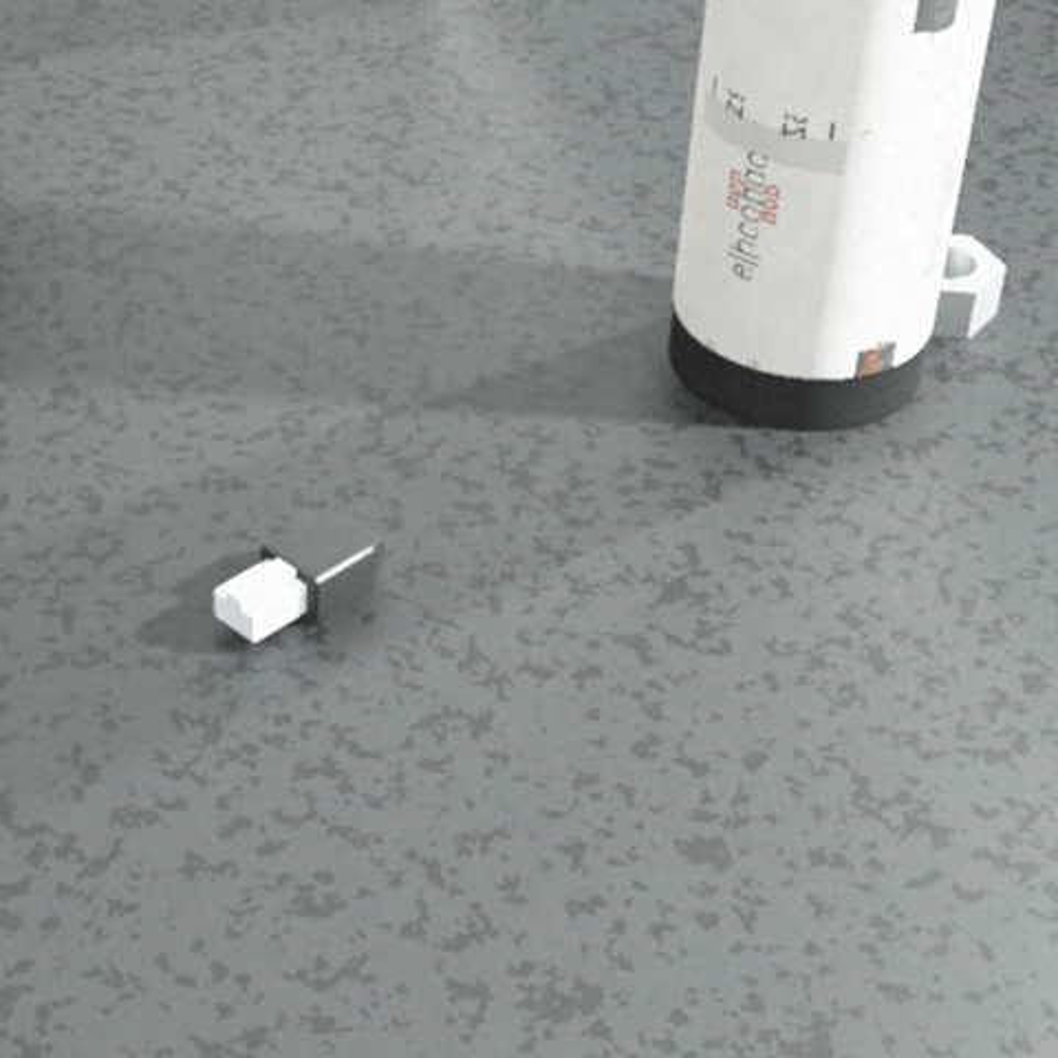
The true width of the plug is 20 mm.
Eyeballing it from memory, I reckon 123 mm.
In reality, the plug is 20 mm wide.
